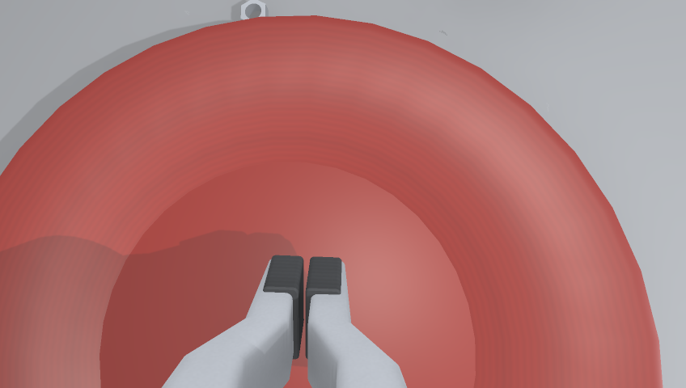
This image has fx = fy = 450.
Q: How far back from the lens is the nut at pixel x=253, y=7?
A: 17.6 centimetres.
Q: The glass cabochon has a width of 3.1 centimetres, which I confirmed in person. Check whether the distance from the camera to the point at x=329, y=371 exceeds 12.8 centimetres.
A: No.
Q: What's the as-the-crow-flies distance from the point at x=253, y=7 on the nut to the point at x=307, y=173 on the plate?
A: 7.1 centimetres.
